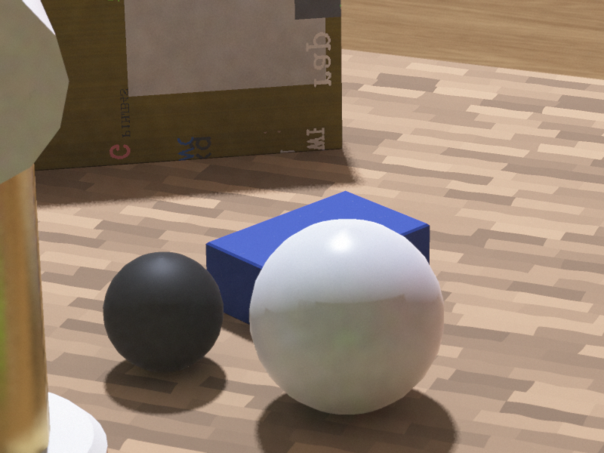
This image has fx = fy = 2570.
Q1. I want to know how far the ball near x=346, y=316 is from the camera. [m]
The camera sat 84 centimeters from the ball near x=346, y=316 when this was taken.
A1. The depth is 0.84 m.

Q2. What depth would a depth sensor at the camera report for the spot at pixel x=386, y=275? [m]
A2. Depth: 0.846 m.

